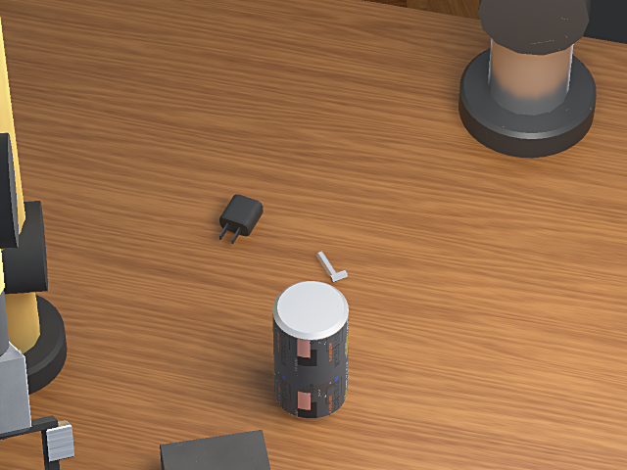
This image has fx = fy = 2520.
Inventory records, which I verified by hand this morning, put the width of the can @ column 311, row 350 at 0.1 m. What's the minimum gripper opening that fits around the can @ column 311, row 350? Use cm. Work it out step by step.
Real size = 10.0 cm (as stated)
No estimate is needed, so the answer is 10.0 cm.
